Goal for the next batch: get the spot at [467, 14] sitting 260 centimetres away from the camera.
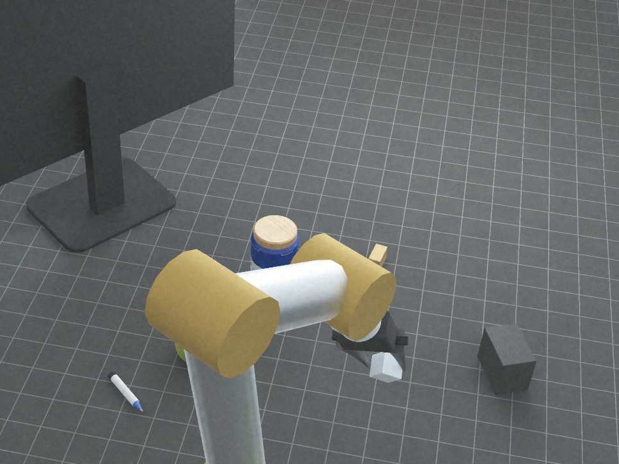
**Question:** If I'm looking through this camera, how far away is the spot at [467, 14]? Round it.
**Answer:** 242 centimetres

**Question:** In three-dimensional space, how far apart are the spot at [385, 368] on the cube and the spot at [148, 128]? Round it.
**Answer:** 82 centimetres

